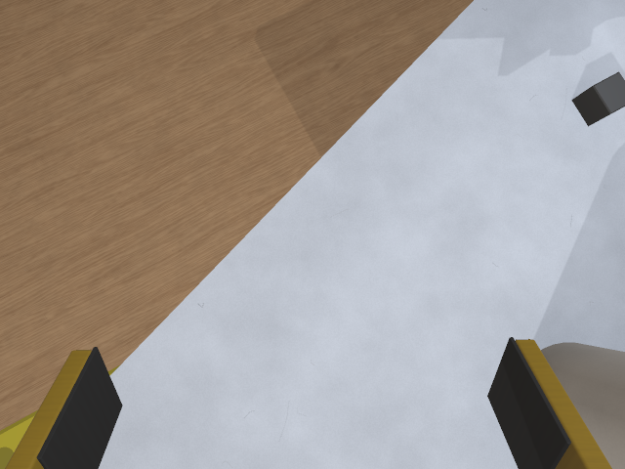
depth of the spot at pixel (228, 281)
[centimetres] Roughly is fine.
24 cm.

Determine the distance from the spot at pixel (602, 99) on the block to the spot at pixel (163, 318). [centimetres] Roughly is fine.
109 cm.

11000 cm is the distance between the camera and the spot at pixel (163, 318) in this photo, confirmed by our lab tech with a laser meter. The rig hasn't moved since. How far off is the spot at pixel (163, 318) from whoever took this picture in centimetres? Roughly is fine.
That 11000 cm doesn't fit this picture. I'd estimate 112 cm.

